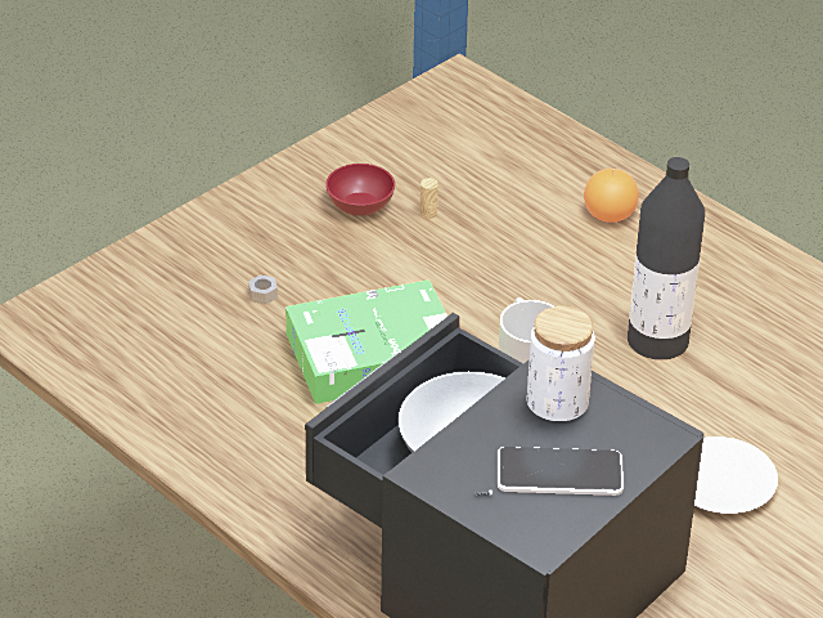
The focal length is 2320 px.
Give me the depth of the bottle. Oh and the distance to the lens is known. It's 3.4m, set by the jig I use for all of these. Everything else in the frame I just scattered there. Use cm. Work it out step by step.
Depth = 340.0 cm (as stated)
There's nothing to calculate: the depth is 340.0 cm.
